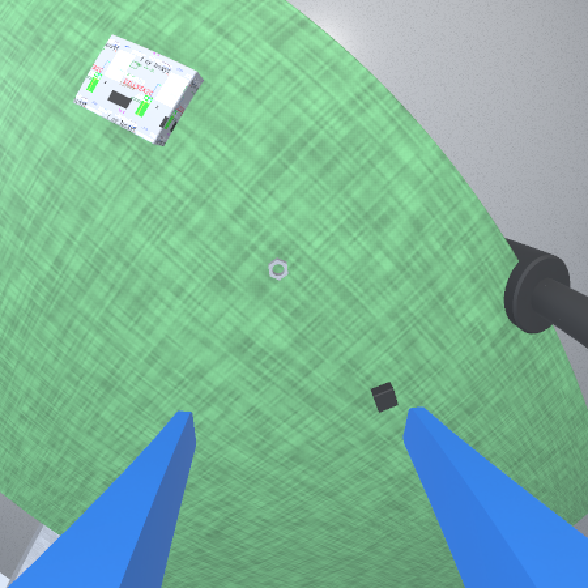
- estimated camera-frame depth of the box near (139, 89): 8.9in
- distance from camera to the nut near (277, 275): 12in
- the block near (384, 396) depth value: 13.5in
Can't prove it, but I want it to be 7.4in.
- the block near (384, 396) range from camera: 13.5in
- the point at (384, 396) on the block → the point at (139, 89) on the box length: 14.3in
